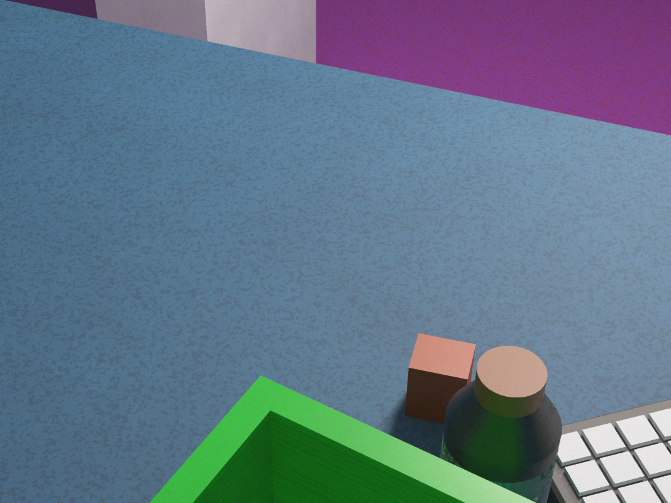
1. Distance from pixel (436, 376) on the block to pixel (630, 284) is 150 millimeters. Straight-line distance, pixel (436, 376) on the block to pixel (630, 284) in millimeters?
150
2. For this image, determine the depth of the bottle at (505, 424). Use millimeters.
426
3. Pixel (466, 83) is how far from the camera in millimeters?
1843
